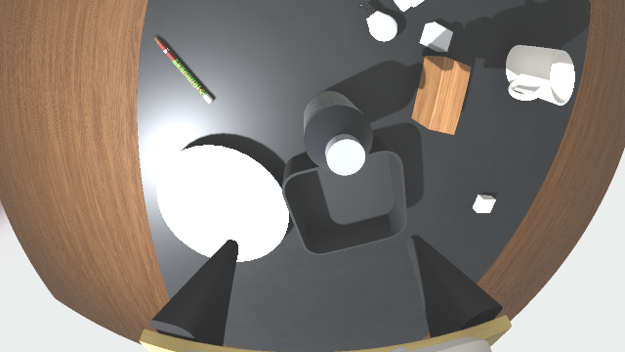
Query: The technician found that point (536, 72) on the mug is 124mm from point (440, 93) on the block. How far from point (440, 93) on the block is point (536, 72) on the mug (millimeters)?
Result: 124
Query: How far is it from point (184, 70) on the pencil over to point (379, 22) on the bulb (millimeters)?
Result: 182
